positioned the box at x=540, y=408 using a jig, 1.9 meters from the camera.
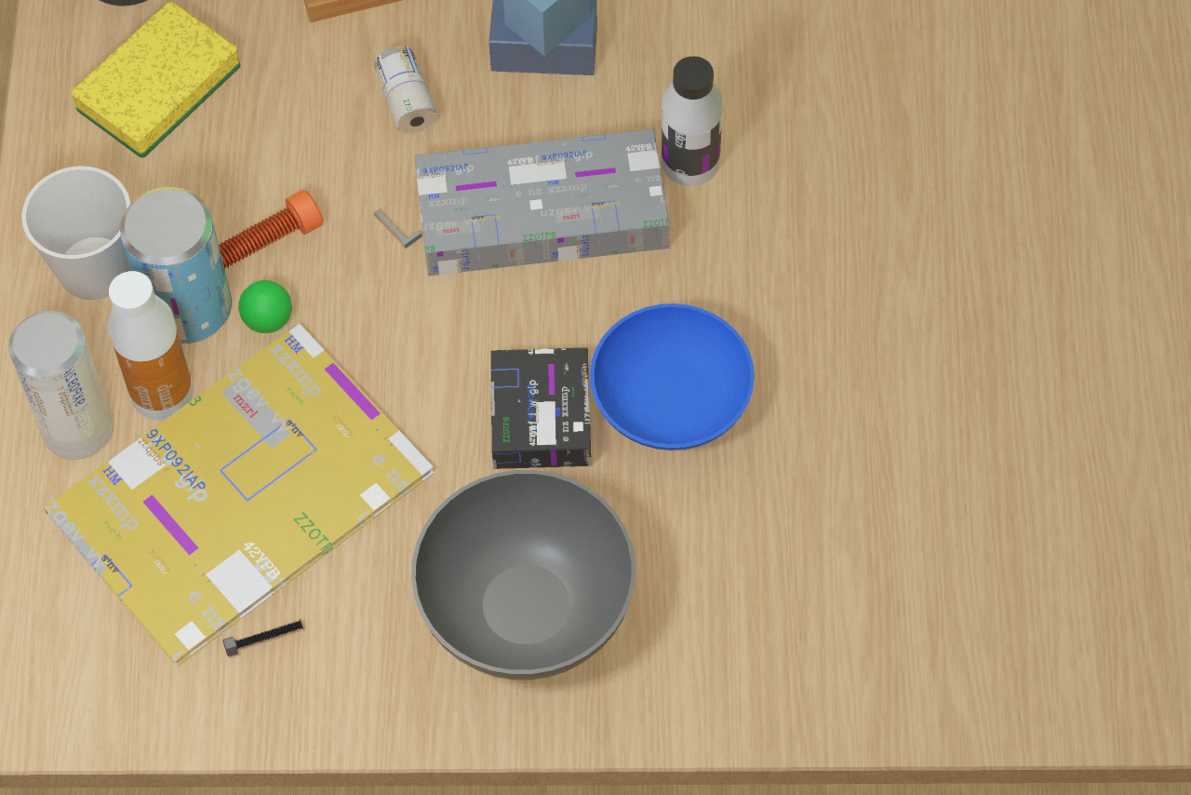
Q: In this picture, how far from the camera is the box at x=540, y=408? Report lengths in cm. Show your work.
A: Distance ≈ 190.0 cm (given)
No estimate is needed, so the answer is 190.0 cm.
